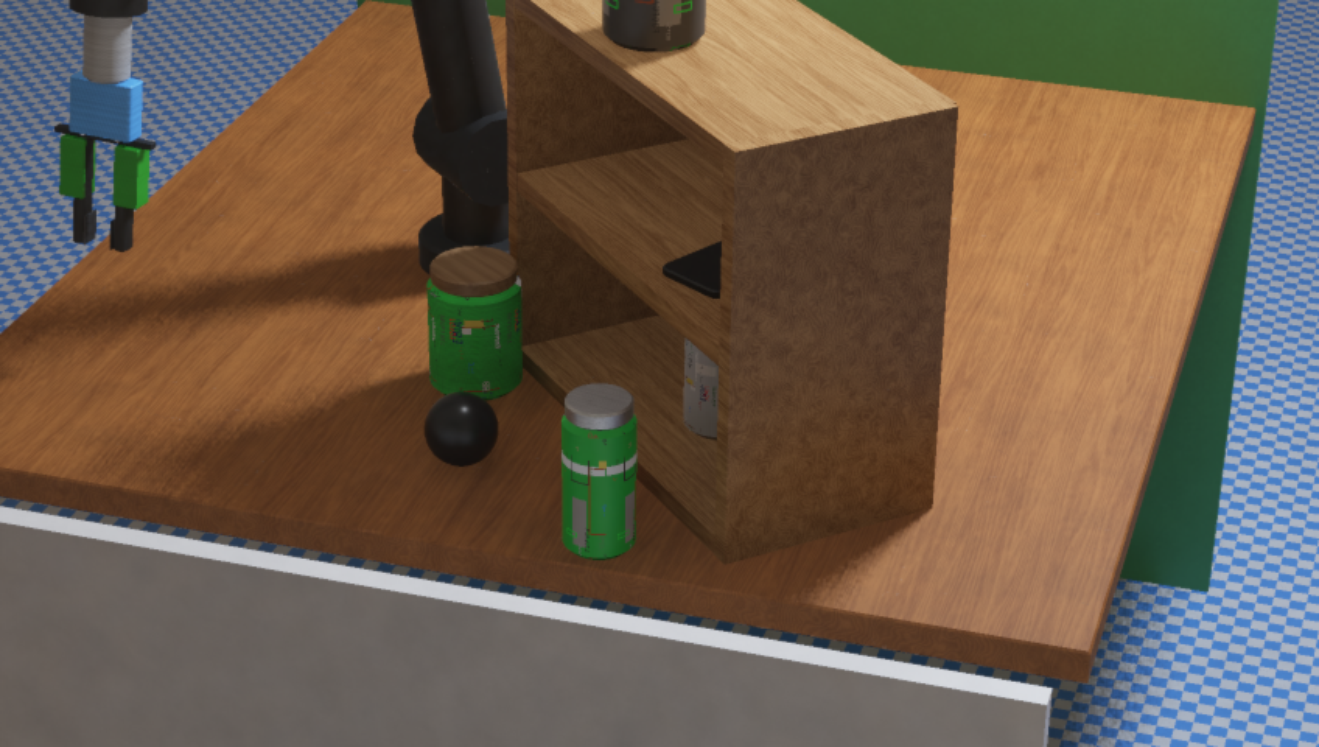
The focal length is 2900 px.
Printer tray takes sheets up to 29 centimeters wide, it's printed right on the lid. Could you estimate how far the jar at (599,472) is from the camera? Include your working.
Physical span ≈ 5.9 cm
Edges: (562, 471), (635, 471)
Span in the image = 635 - 562 = 73 px
Distance from the camera = focal length × physical span / span in the image = 2900 × 5.9 / 73 = 234.4 cm
